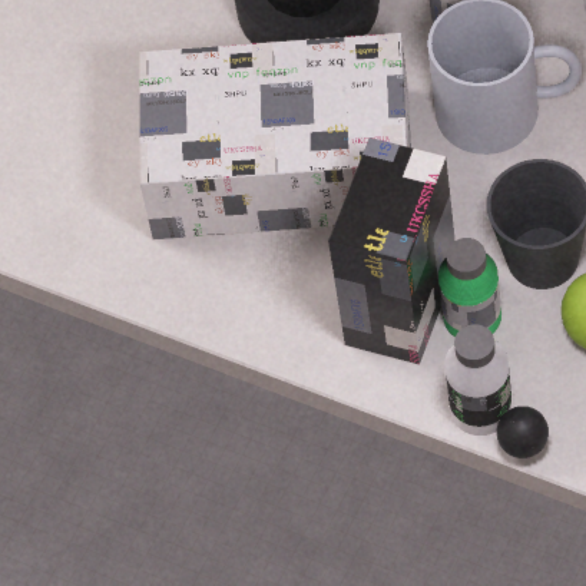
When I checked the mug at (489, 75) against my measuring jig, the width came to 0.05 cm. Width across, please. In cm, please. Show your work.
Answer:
0.05 cm can't be right, so I'll go by the picture.
Depth: about 310.5 cm
Endpoints: (434, 23), (535, 120)
Span in the image = sqrt((535 - 434)^2 + (120 - 23)^2) = 140 px
Focal length: about 3900 px
True span = depth * span in the image / focal length = 310.5 * 140 / 3900 = 11.1 cm
